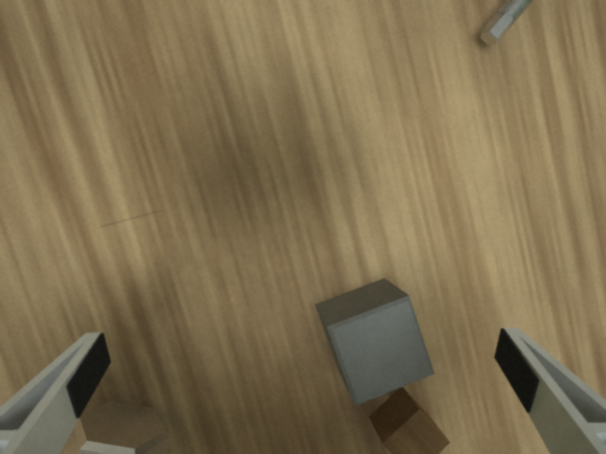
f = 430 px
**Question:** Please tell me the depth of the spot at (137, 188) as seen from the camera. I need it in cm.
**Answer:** Roughly 16.5 centimetres.

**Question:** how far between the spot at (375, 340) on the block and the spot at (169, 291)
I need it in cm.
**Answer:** Roughly 8.2 centimetres.

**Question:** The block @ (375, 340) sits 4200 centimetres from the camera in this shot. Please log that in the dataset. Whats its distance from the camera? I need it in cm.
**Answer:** It looks closer to 14.9 centimetres, so I'd double-check that 4200 centimetres.

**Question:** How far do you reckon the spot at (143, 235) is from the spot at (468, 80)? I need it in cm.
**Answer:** Roughly 14.6 centimetres.

